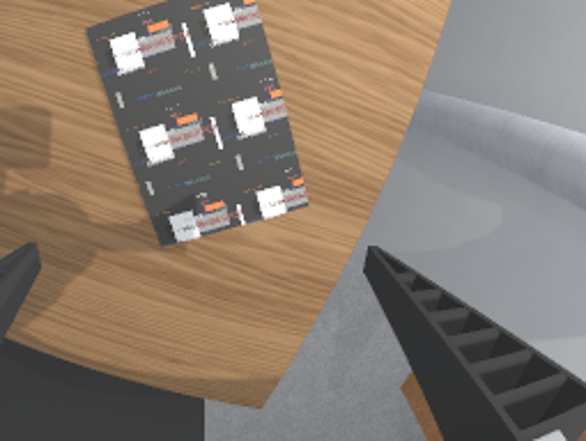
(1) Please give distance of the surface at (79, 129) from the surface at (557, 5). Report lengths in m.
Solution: 0.753 m.
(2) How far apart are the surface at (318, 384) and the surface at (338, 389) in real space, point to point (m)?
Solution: 0.087 m.
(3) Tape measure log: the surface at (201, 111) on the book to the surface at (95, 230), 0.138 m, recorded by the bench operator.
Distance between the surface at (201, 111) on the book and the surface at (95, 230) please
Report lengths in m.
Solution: 0.138 m.
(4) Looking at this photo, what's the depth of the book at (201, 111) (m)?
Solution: 0.285 m.
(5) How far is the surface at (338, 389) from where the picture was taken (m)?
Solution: 1.36 m.
